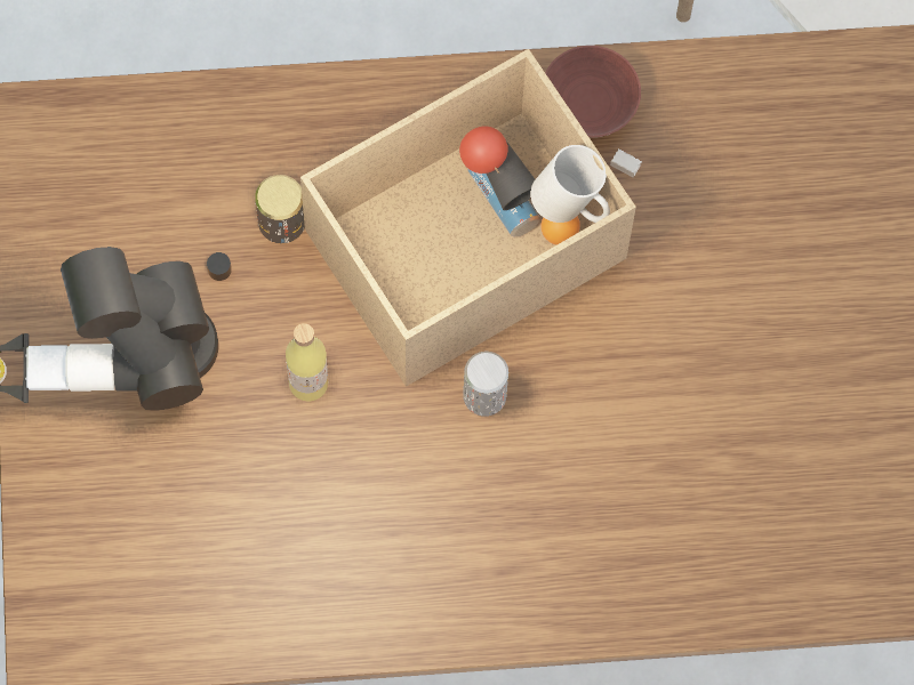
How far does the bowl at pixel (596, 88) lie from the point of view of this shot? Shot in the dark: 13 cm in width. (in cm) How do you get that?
True size ≈ 11.8 cm
Opposite edges: (568, 106), (630, 64)
Size in the image = sqrt((630 - 568)^2 + (106 - 64)^2) = 75 px
Focal length ≈ 3160 px
Depth = focal length * true size / size in the image = 3160 * 11.8 / 75 = 497.2 cm
